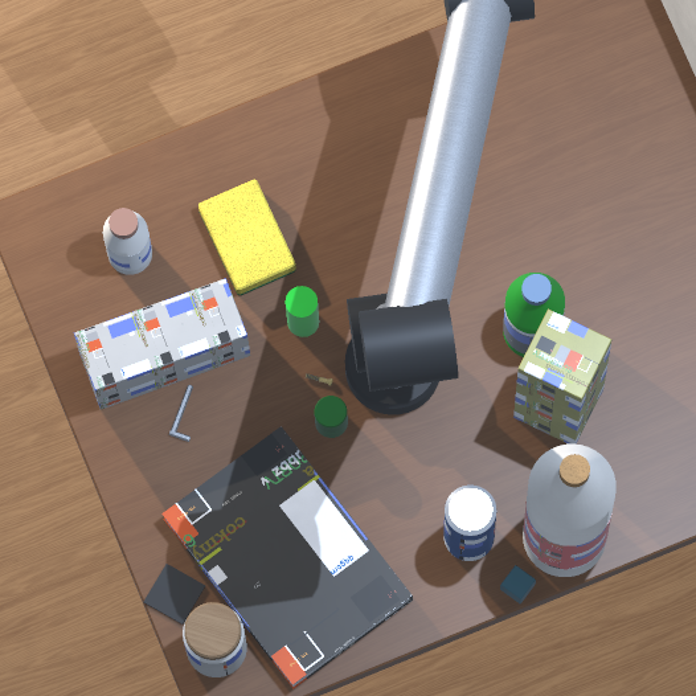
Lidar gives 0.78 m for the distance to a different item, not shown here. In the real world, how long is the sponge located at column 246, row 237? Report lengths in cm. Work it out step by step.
Depth ~ 483.3 cm
Opposite edges: (226, 192), (268, 283)
Apparent size = sqrt((268 - 226)**2 + (283 - 192)**2) = 100 px
Focal length ~ 4570 px
True size = depth * apparent size / focal length = 483.3 * 100 / 4570 = 10.6 cm
